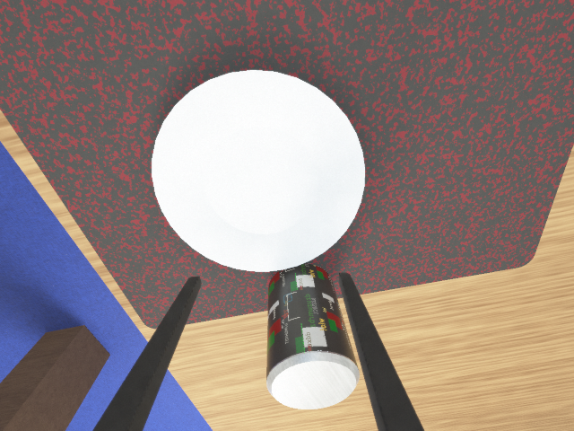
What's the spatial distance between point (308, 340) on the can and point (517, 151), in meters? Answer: Approximately 0.251 metres.
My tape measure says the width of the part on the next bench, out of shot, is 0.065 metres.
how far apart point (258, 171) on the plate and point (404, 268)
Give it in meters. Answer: approx 0.199 metres
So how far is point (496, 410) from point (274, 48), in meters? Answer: I'd say 0.673 metres.
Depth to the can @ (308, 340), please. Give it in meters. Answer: 0.191 metres or so.
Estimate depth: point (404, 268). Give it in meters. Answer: Around 0.289 metres.
